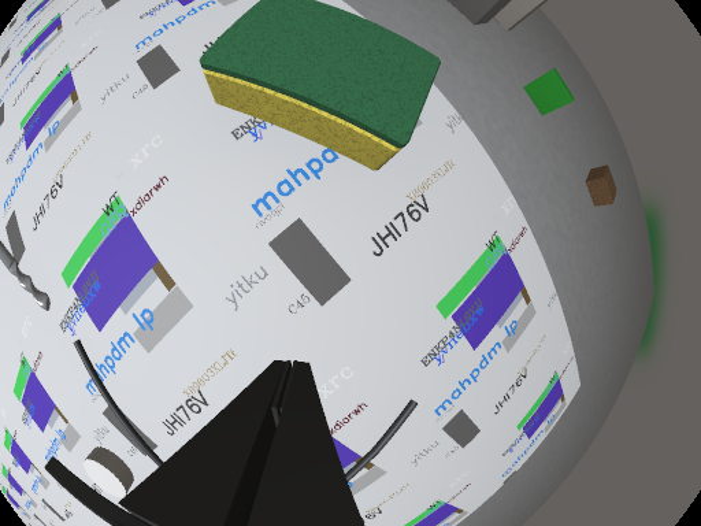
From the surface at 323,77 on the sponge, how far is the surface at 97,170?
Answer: 5 inches
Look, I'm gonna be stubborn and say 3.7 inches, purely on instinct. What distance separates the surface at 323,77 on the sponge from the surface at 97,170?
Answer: 5 inches
